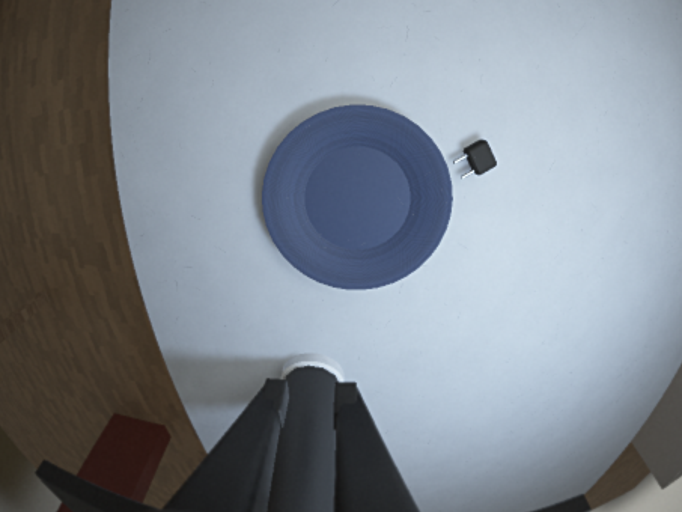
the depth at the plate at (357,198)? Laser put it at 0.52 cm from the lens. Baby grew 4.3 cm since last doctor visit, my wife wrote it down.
I think there's been a mix-up: it looks like 34.7 cm, not 0.52 cm.

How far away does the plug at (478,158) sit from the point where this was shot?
Approx. 31.4 cm

